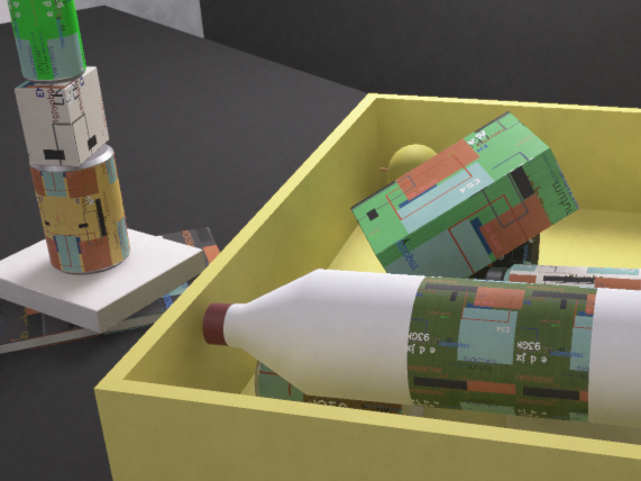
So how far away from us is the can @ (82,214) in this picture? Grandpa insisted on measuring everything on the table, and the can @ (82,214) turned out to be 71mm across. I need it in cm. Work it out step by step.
Physical size: about 7.1 cm (from the question)
Edge pixels: (41, 221), (121, 204)
Size in pixels = sqrt((121 - 41)^2 + (221 - 204)^2) = 82 px
Focal length: about 980 px
Depth = focal length * physical size / size in pixels = 980 * 7.1 / 82 = 84.9 cm
